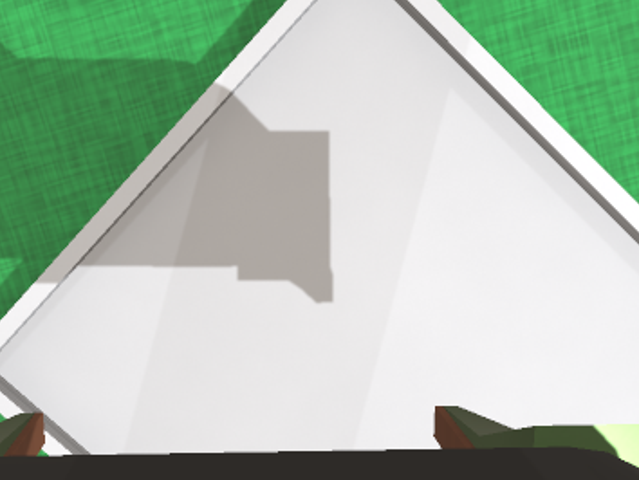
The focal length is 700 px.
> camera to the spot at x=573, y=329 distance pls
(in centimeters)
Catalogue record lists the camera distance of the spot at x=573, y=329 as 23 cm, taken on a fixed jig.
23
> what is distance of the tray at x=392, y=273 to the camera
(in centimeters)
22.3
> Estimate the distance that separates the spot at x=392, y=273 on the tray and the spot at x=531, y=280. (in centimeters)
4.3
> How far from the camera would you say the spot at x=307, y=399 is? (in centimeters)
22.5
